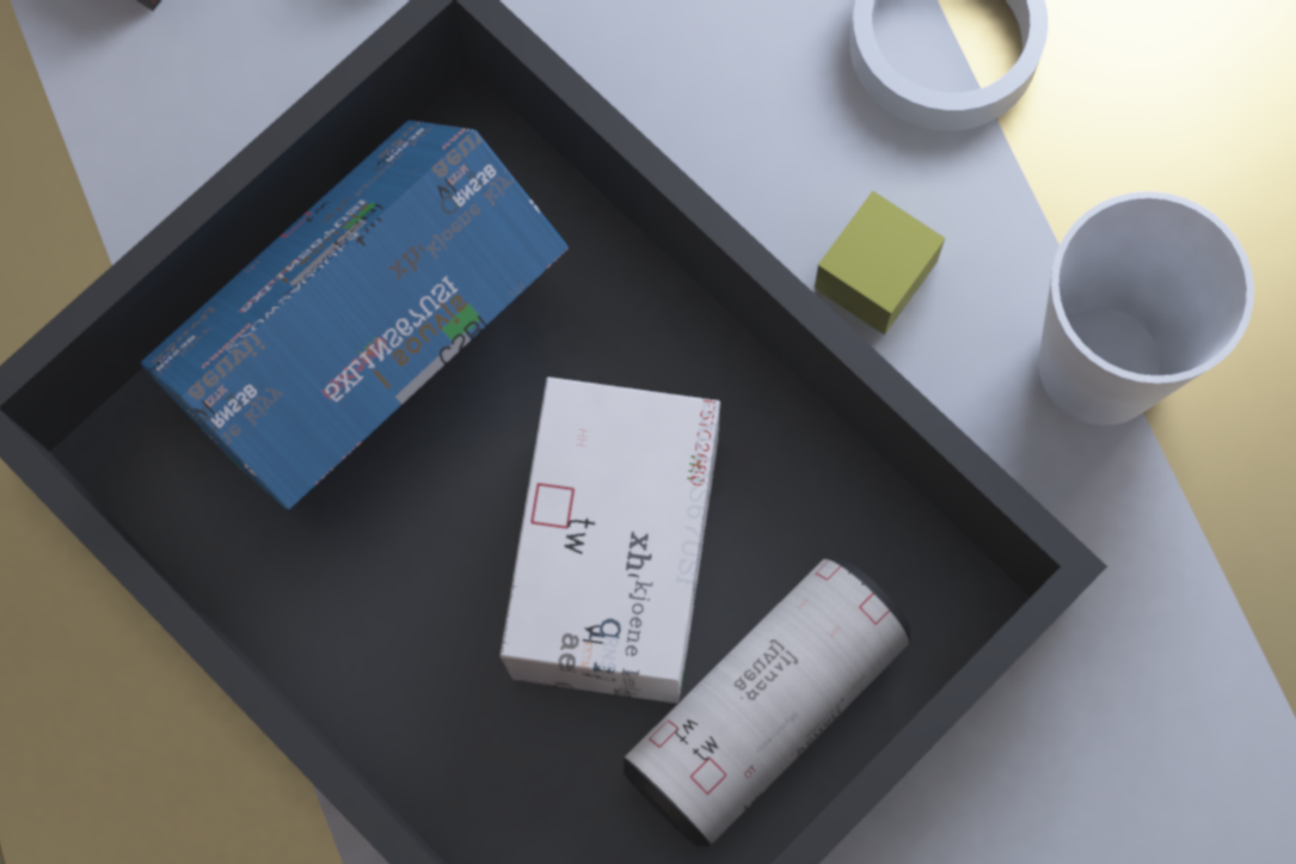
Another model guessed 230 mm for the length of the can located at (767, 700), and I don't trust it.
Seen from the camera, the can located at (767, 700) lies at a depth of 858 mm.
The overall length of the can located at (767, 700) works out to 135 mm.
